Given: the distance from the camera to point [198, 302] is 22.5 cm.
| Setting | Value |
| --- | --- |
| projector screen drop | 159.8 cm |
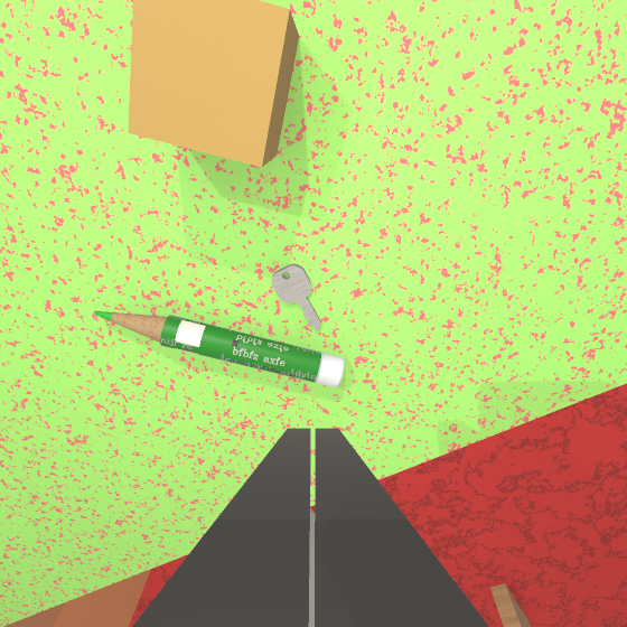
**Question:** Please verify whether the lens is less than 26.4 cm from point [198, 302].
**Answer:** Yes.

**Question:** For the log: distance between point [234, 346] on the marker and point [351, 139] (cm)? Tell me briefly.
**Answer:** Straight line: 11.7 cm.

